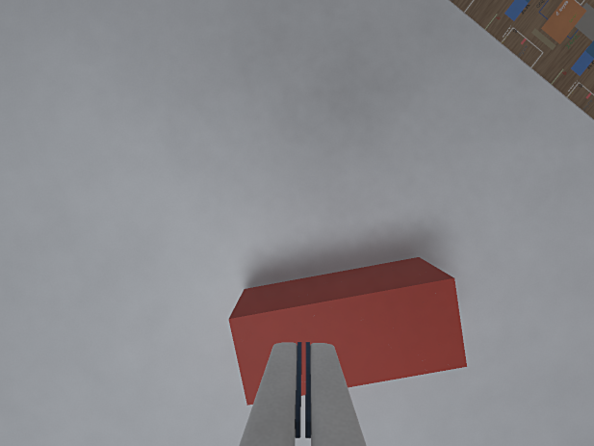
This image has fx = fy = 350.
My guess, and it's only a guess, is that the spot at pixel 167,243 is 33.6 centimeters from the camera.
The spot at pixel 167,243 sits 24.8 centimeters from the camera.
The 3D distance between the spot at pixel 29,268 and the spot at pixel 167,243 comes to 10.2 centimeters.
